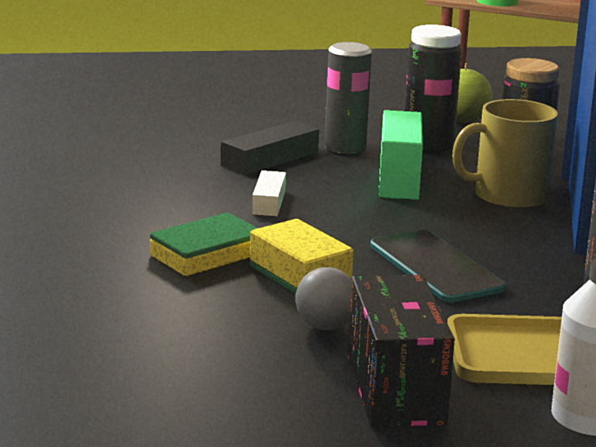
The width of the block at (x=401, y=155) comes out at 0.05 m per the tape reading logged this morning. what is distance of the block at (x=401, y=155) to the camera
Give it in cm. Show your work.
Physical size = 5.0 cm, as given
Endpoints: (381, 153), (421, 156)
Apparent size = √((421 − 381)² + (156 − 153)²) = 40 px
Focal length ≈ 1330 px
Depth = focal length × physical size ÷ apparent size = 1330 × 5.0 ÷ 40 = 166.2 cm
